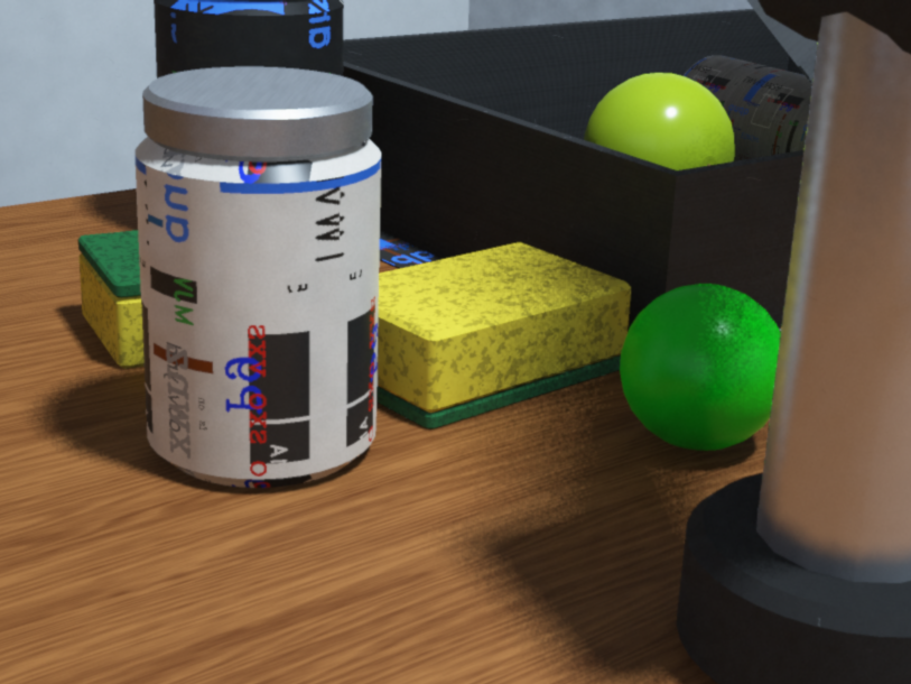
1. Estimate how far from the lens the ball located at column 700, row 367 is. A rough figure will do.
47cm
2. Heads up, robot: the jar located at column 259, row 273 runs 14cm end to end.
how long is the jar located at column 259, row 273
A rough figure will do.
14cm
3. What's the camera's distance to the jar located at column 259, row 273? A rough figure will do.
45cm
